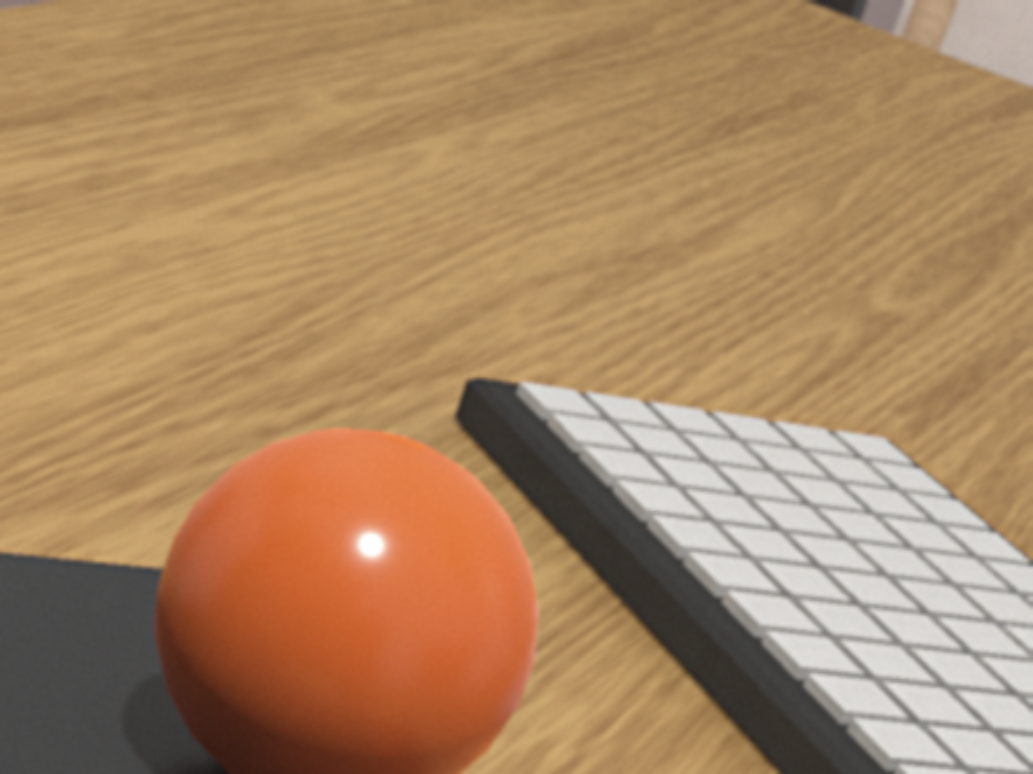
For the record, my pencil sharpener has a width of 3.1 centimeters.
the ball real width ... 4.2 centimeters
